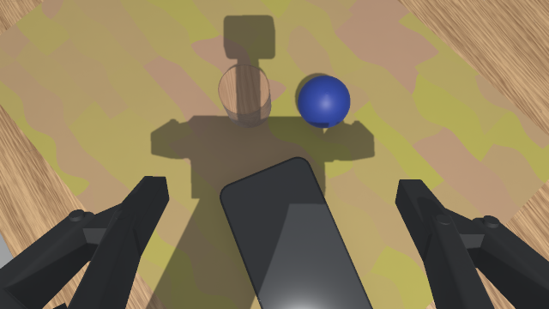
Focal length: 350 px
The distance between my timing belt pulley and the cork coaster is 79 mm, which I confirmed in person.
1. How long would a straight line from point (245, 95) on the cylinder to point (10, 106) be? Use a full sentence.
Measured point to point, point (245, 95) on the cylinder and point (10, 106) are 211 mm apart.
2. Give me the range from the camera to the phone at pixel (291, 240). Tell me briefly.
The depth of the phone at pixel (291, 240) is 271 mm.
